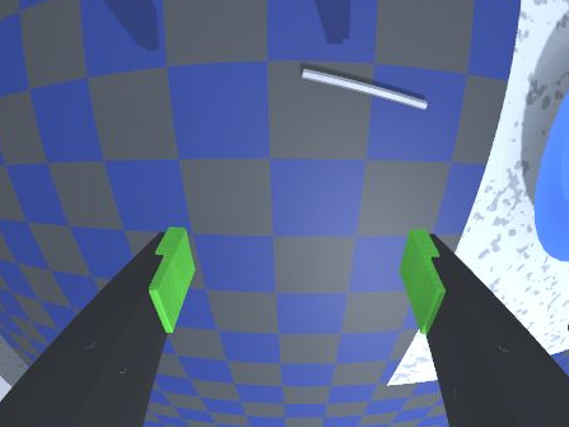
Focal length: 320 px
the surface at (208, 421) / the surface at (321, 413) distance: 176 mm
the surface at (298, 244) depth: 205 mm
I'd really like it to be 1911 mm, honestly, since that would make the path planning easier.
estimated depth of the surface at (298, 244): 205 mm
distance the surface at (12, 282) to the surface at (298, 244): 327 mm
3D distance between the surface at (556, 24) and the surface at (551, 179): 100 mm
